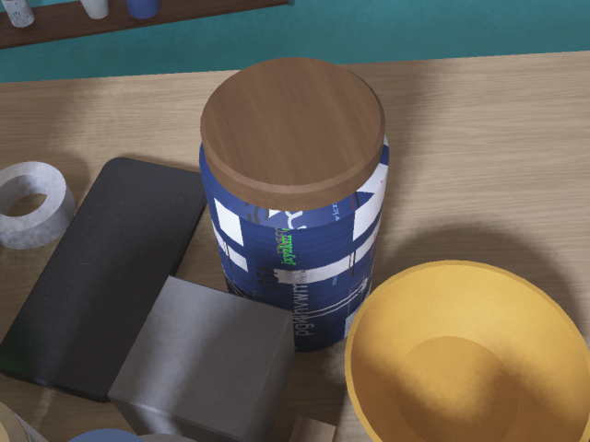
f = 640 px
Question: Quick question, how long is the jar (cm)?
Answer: 13

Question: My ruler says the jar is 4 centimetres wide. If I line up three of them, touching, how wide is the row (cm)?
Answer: 12

